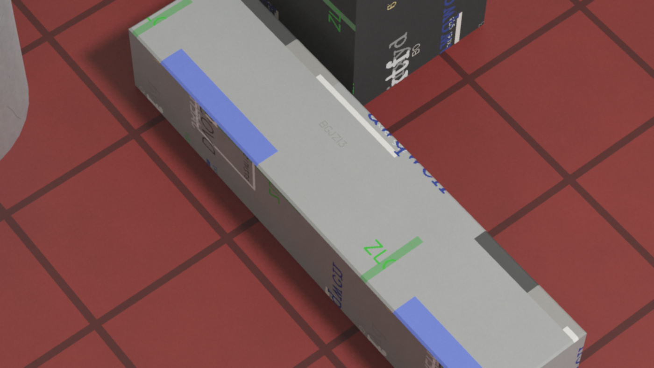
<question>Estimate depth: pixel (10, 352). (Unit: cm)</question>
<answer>67.2 cm</answer>
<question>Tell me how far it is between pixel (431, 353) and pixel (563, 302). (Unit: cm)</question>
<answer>7.1 cm</answer>
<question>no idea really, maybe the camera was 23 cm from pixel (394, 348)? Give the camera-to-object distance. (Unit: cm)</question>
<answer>66 cm</answer>
